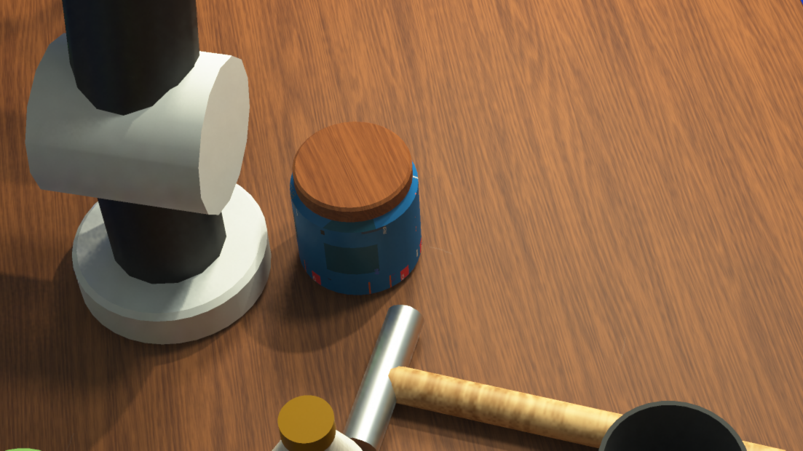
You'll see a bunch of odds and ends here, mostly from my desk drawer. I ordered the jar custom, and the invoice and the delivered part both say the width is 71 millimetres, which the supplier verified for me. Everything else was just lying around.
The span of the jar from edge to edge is 71 millimetres.
